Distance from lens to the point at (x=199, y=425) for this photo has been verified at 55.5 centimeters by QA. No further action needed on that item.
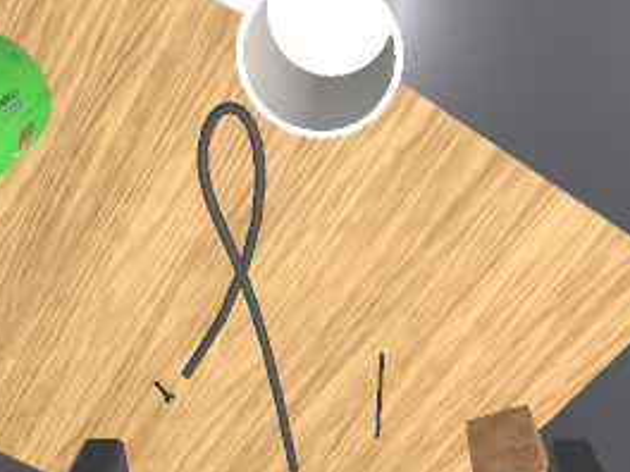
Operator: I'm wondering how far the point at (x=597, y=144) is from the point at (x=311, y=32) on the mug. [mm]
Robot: 163
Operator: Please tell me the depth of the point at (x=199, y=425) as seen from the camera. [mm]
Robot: 555
